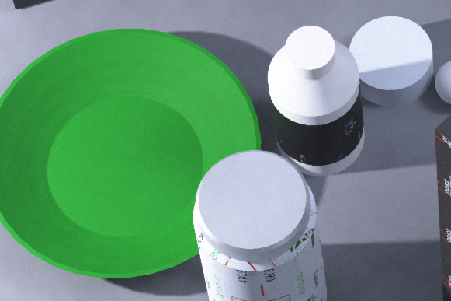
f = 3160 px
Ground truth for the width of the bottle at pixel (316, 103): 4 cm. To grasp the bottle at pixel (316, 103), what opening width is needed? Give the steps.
Physical size = 4.0 cm (given)
No estimate is needed, so the answer is 4.0 cm.
